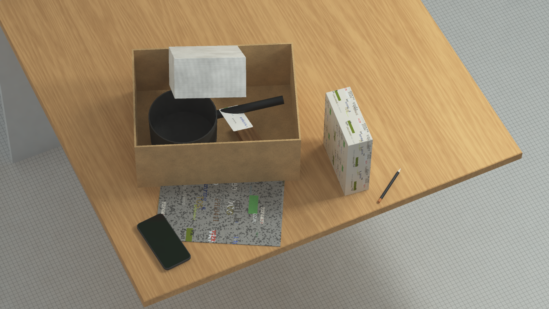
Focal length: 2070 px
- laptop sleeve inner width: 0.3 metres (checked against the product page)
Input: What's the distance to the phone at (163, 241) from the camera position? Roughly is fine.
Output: 5 metres
